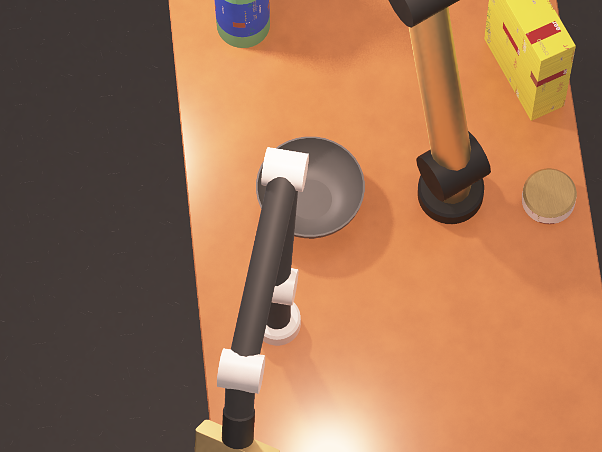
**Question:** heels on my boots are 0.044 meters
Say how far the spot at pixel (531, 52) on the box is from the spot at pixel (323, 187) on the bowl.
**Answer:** 0.4 meters

